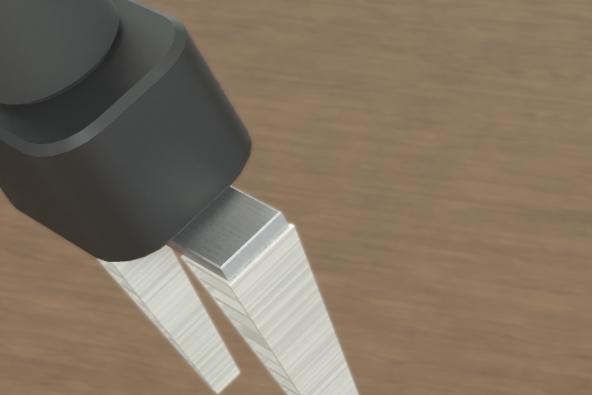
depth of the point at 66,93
Along the camera's viewing axis, the point at 66,93 is 0.657 m out.
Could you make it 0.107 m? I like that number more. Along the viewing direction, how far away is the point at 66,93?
The depth of the point at 66,93 is 0.657 m.
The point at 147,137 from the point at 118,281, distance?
A string stretched from the point at 147,137 to the point at 118,281 would measure 0.133 m.
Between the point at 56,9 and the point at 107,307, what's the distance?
The point at 56,9 and the point at 107,307 are 2.08 m apart.
